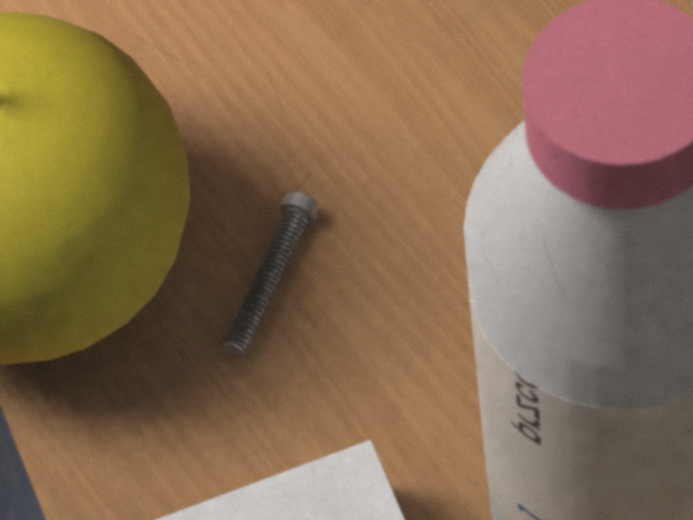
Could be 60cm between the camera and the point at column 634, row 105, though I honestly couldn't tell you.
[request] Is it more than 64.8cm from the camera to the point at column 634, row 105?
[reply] no
